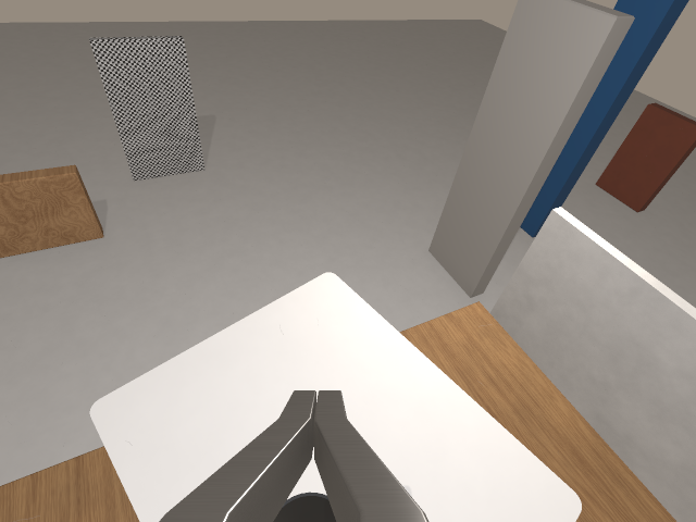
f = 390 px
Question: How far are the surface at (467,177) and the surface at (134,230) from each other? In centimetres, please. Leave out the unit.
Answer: 142.4

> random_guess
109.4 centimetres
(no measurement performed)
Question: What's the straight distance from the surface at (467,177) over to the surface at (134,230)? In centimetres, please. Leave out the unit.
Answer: 142.4

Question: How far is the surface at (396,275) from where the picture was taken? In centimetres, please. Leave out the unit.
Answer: 171.1

